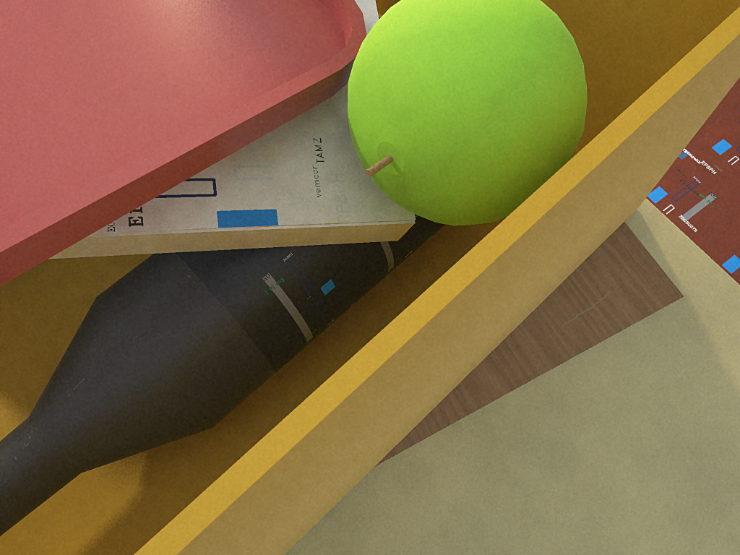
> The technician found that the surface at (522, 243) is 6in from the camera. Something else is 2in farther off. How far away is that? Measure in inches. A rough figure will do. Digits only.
8
